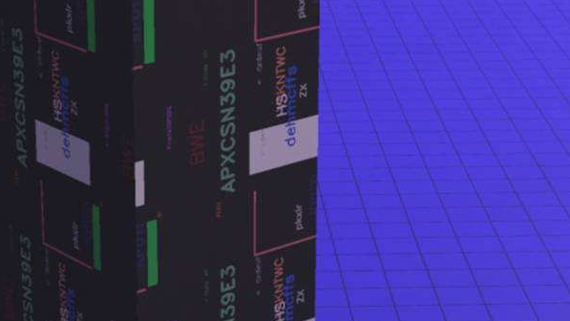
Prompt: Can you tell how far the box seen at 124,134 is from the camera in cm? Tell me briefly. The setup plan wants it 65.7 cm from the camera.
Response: Around 42.5 cm.

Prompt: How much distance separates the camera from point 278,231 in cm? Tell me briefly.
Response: 46 cm.

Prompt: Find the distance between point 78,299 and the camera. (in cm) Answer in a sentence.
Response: The depth is 45.6 cm.

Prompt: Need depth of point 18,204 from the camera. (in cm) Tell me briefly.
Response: Around 46.9 cm.

